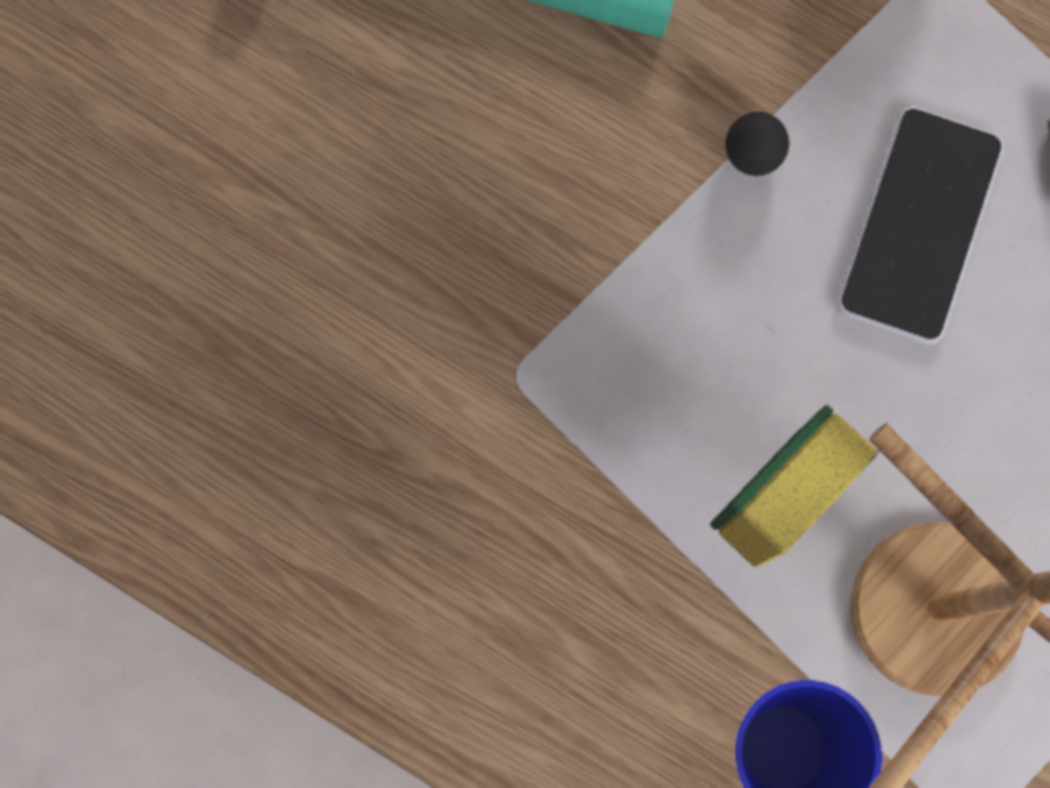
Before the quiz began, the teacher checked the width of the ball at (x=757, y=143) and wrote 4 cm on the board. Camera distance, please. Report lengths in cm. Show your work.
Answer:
True size ≈ 4.0 cm (as stated)
Edge pixels: (725, 143), (788, 143)
Size in the image = 788 - 725 = 63 px
Focal length ≈ 1720 px
Distance = focal length * true size / size in the image = 1720 * 4.0 / 63 = 109.2 cm
